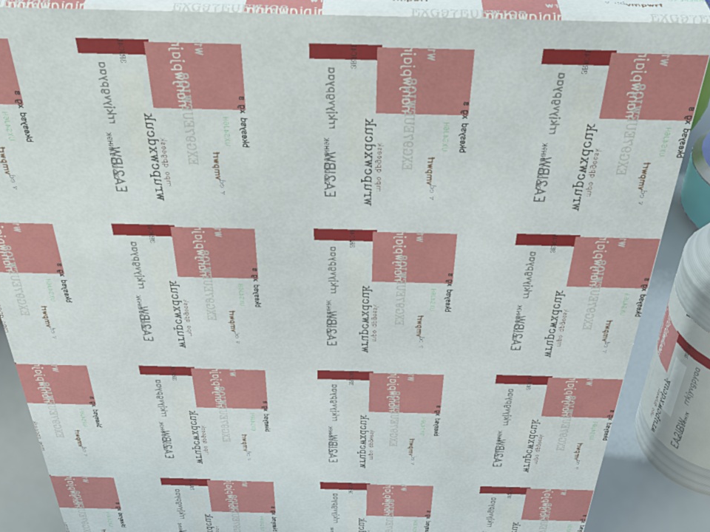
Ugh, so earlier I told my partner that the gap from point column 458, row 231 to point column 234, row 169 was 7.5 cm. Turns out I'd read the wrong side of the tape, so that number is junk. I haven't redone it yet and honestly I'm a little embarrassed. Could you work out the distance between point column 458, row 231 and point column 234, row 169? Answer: 5.7 cm
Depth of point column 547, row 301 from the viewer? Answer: 25.7 cm
